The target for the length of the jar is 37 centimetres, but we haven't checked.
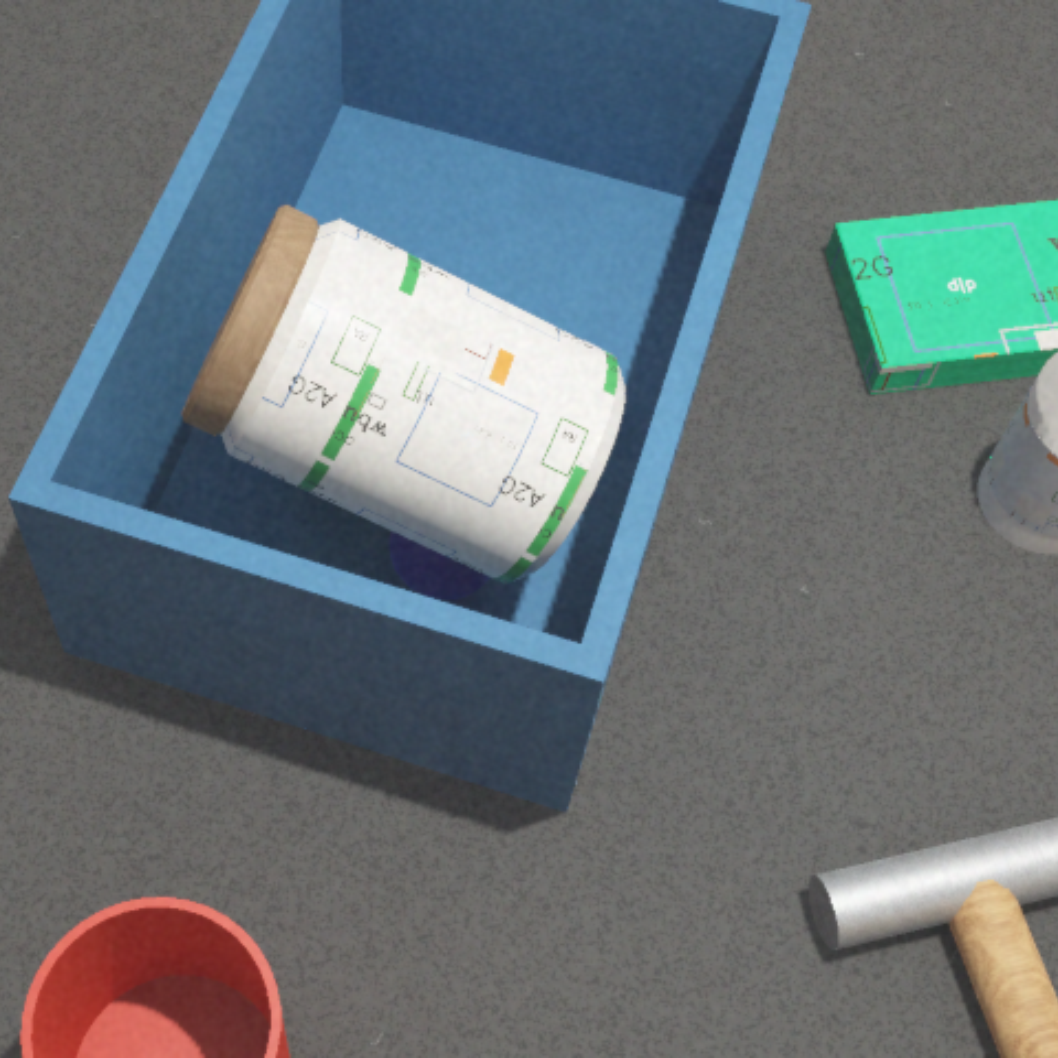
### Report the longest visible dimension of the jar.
13 centimetres

